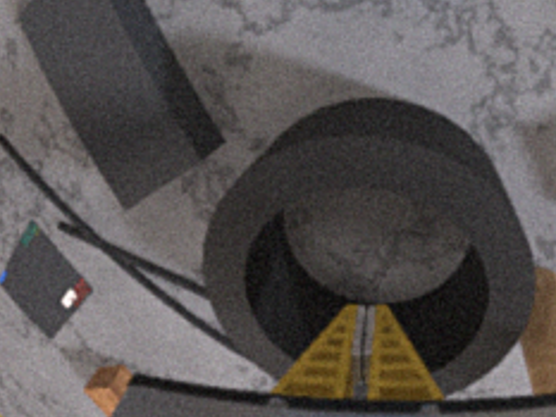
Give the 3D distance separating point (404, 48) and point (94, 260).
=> Approximately 18.7 cm.
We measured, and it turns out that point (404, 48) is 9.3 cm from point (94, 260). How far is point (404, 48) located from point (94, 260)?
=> 9.3 cm.
